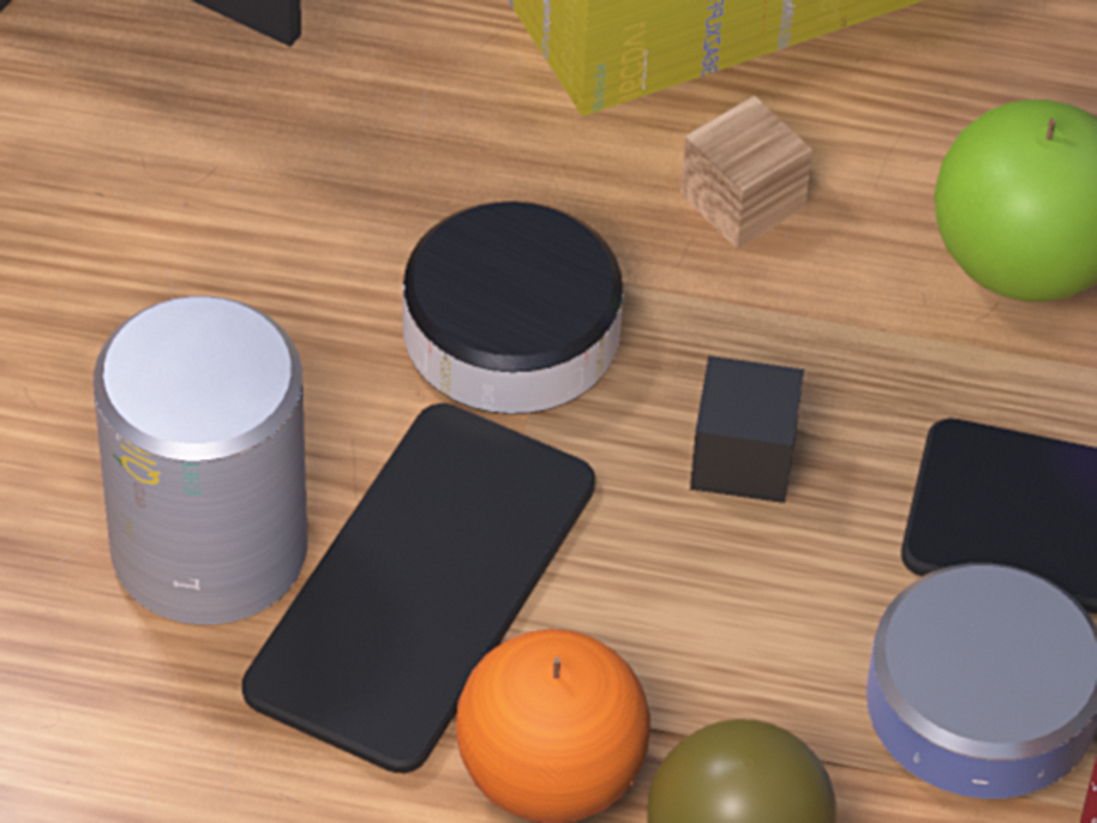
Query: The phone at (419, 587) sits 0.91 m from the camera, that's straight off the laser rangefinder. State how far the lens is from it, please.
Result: 0.91 m.
